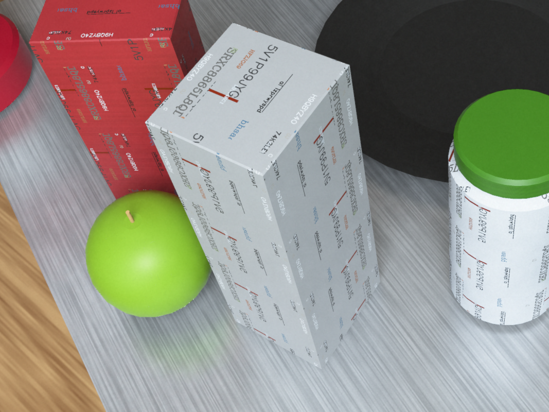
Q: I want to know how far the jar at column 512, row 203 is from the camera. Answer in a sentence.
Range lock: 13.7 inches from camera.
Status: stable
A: Measured from the camera, the jar at column 512, row 203 is 13.7 inches away.
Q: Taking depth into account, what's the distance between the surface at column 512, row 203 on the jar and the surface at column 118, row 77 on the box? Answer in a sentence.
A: The direct distance between the surface at column 512, row 203 on the jar and the surface at column 118, row 77 on the box works out to 7.6 inches.
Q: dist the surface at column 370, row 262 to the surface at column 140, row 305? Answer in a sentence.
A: The 3D distance between the surface at column 370, row 262 and the surface at column 140, row 305 comes to 4.7 inches.
